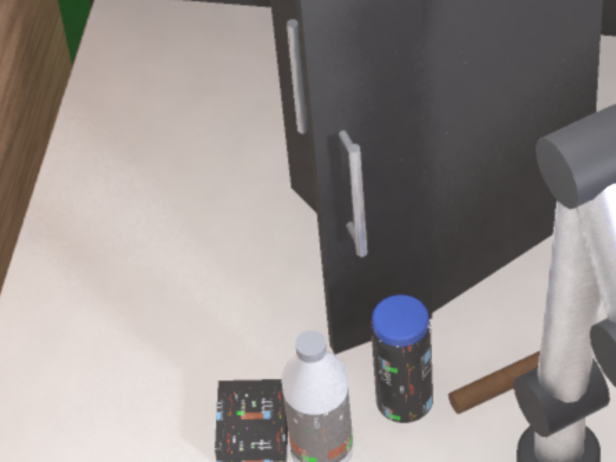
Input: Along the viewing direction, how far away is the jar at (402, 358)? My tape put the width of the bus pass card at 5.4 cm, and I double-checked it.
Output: About 222 cm
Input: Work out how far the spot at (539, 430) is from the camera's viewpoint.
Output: About 216 cm
